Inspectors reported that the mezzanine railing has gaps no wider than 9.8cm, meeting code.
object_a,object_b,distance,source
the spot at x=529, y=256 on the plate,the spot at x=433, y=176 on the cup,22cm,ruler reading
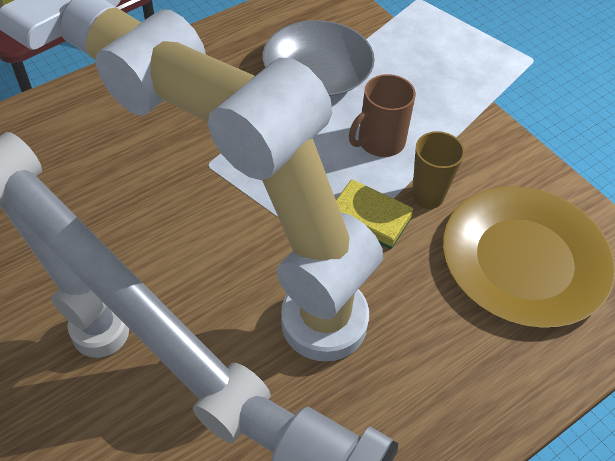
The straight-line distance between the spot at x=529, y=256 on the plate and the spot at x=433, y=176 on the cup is 22cm.
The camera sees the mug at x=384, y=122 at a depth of 136.4cm.
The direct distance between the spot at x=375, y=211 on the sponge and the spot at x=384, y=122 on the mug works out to 16.9cm.
